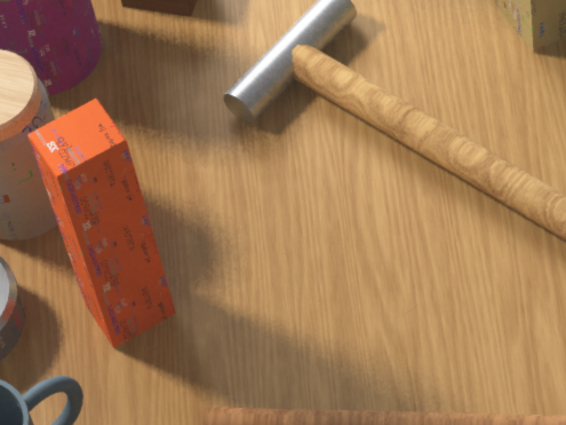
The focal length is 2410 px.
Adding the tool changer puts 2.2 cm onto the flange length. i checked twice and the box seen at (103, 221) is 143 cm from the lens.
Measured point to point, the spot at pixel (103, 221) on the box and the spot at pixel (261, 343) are 15 cm apart.
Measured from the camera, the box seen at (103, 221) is 143 cm away.
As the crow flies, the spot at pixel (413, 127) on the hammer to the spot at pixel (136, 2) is 23 cm.
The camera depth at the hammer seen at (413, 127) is 157 cm.
